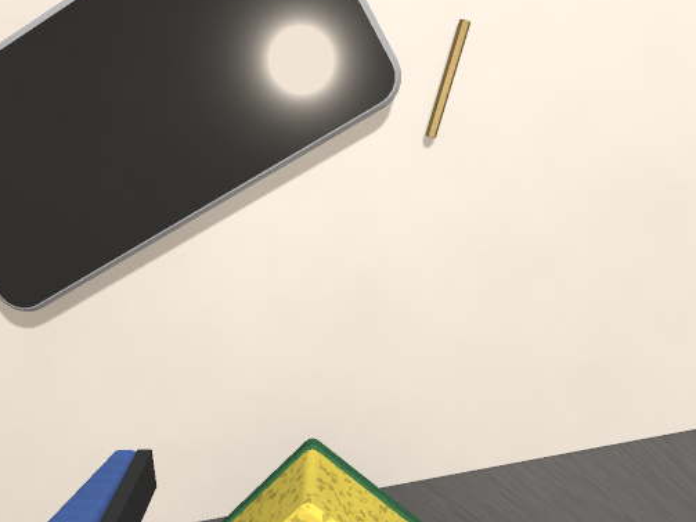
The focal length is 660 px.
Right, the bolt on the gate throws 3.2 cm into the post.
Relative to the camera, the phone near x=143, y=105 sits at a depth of 19.5 cm.
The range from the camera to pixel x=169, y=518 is 25 cm.
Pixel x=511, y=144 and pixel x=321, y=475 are 12.6 cm apart.
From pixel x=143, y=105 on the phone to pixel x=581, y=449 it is 19.3 cm.
